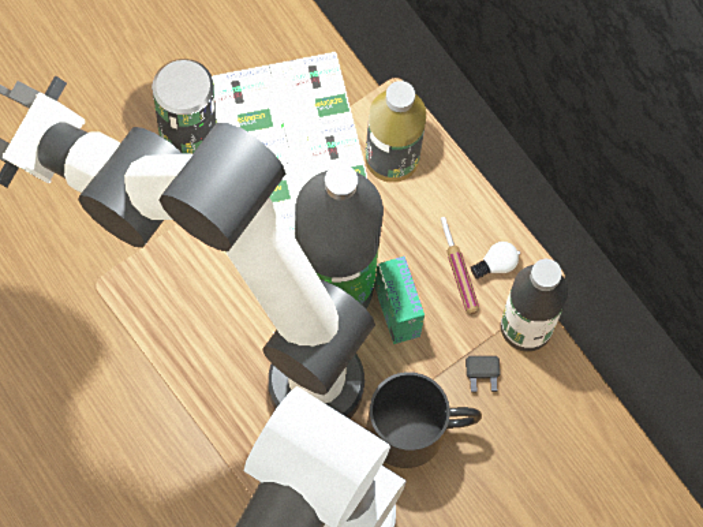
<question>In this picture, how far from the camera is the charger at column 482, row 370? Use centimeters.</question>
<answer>212 centimetres</answer>
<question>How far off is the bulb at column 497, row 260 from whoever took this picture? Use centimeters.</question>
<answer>215 centimetres</answer>
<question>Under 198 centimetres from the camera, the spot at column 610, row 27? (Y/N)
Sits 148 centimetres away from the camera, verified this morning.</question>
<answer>Y</answer>
